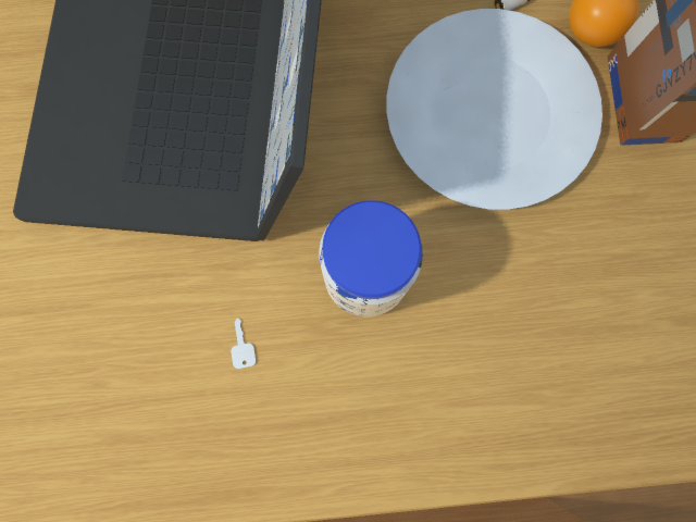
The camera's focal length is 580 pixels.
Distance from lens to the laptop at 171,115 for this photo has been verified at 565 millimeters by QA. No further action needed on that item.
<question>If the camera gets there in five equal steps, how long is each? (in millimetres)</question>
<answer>113</answer>
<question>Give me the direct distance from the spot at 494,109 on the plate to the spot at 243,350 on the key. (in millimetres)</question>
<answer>340</answer>
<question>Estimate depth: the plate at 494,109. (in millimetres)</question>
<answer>575</answer>
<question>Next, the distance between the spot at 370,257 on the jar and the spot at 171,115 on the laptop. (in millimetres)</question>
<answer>275</answer>
